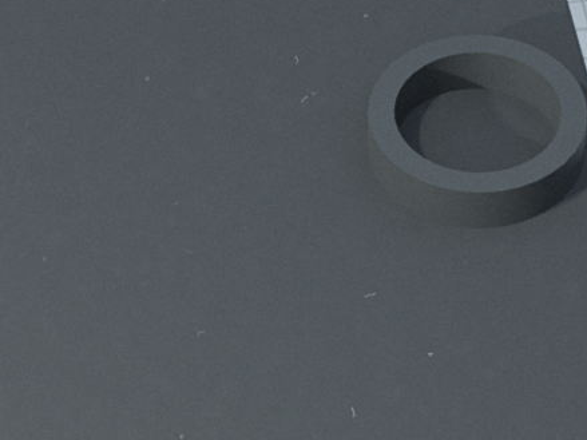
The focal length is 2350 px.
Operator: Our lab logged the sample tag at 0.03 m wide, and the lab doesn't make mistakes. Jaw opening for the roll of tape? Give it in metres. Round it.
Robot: 0.1
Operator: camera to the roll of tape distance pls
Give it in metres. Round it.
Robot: 1.03
